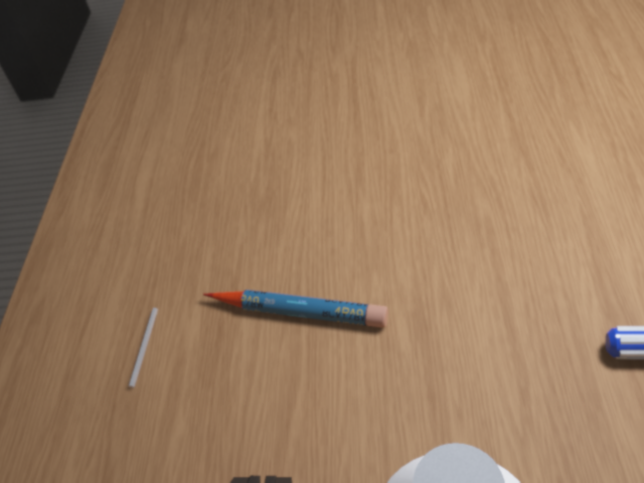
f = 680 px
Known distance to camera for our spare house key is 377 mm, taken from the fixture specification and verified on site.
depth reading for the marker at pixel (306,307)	442 mm
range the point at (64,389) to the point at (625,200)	404 mm
